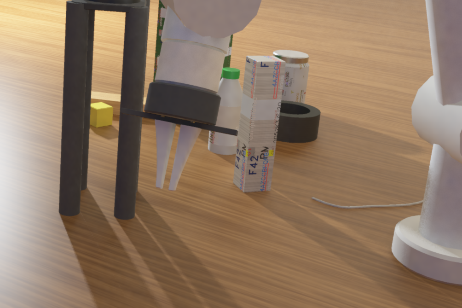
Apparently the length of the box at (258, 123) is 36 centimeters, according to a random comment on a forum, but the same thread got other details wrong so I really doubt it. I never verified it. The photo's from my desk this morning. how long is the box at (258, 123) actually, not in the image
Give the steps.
Depth ~ 107.1 cm
Endpoints: (252, 191), (266, 55)
Size in the image = sqrt((266 - 252)**2 + (191 - 55)**2) = 137 px
Focal length ~ 740 px
Actual size = depth * size in the image / focal length = 107.1 * 137 / 740 = 19.8 cm
